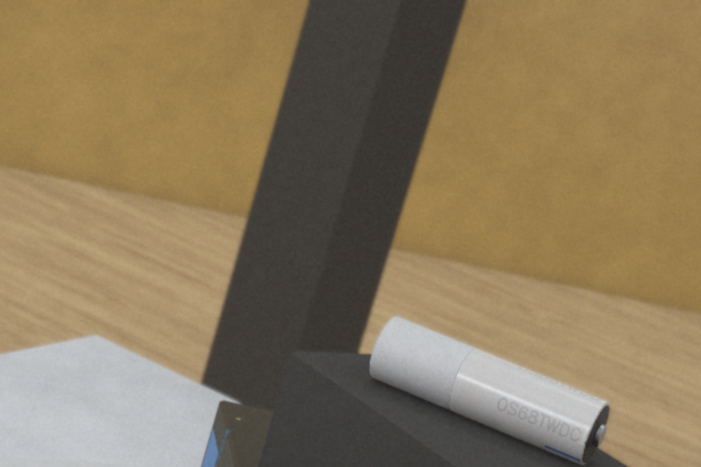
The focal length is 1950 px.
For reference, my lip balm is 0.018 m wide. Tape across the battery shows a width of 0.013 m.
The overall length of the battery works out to 0.049 m.
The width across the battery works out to 0.013 m.
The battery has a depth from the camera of 0.379 m.
